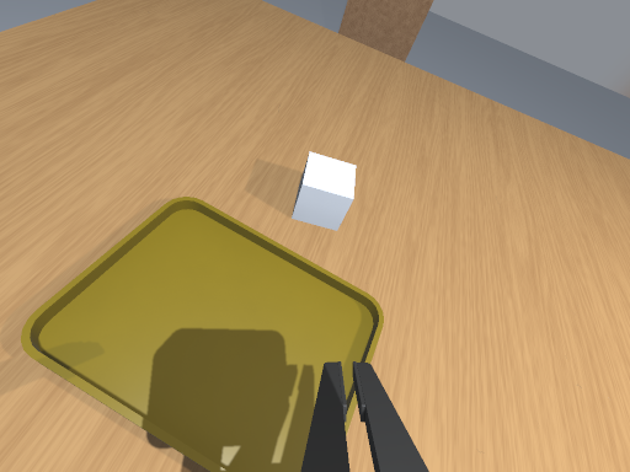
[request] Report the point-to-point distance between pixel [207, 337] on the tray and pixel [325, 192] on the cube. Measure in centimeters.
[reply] I'd say 12.5 centimetres.
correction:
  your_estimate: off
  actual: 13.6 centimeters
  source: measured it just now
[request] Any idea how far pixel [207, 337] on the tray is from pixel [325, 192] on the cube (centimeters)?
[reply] Based on your figure, 13.6 centimetres.
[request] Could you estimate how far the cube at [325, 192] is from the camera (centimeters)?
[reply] The depth is 25.5 centimetres.
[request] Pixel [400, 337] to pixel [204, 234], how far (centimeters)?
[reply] I get 17 centimetres.
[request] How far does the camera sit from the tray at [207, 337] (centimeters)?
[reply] That's 20.3 centimetres.
